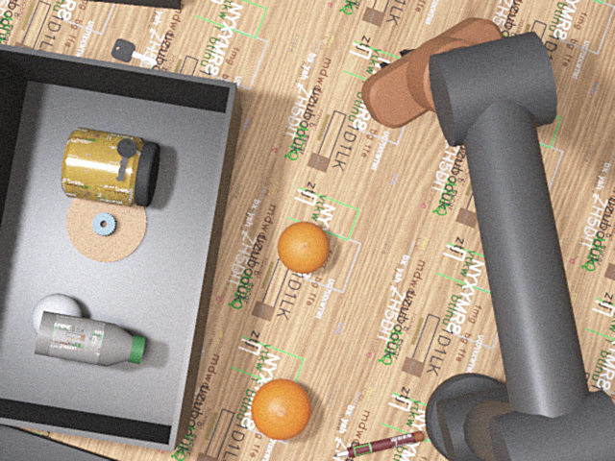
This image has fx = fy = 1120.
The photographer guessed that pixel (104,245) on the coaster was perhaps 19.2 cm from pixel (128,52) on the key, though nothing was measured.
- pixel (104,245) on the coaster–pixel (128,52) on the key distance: 22.9 cm
